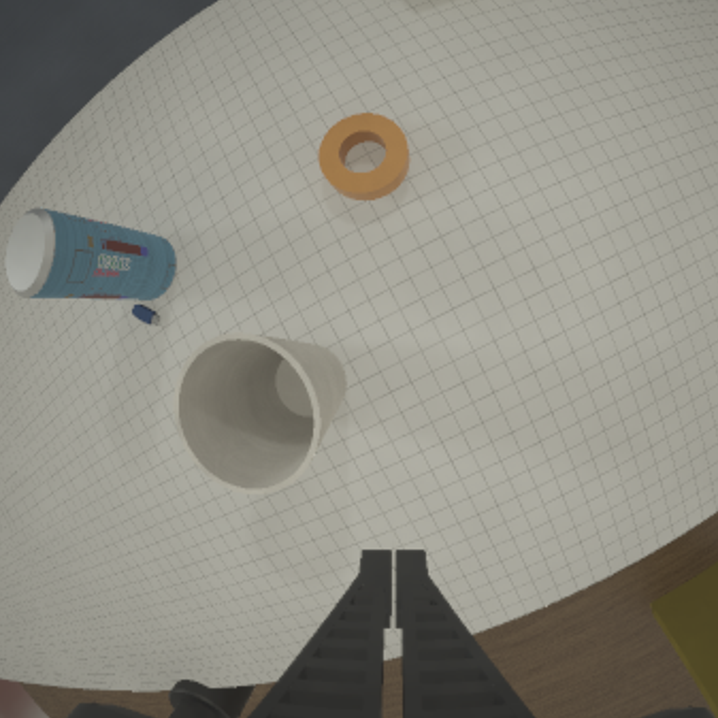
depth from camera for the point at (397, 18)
258 millimeters
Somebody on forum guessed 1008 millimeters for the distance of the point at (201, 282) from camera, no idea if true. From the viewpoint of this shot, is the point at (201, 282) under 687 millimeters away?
Yes
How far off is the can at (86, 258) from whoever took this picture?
209 millimeters
